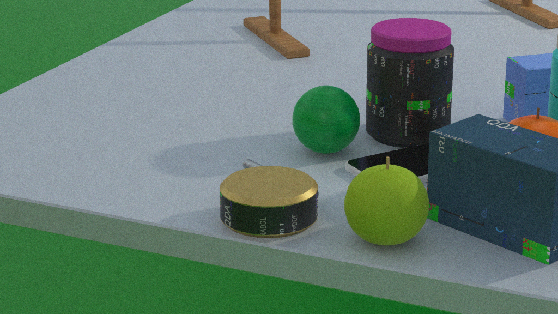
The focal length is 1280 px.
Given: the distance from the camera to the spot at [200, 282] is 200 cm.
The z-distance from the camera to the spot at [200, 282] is 200 cm.
